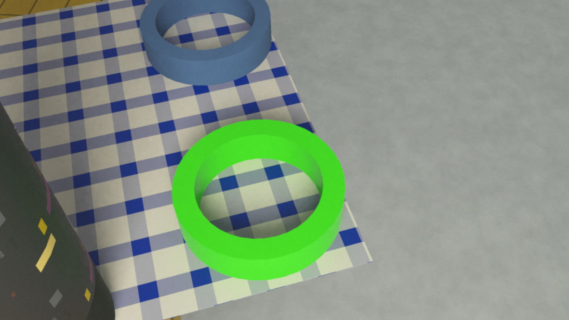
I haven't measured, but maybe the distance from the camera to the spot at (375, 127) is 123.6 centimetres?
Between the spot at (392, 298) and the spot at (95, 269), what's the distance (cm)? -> approx. 109cm
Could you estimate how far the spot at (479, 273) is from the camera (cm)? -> approx. 132.6cm
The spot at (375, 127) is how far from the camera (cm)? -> approx. 161.9cm
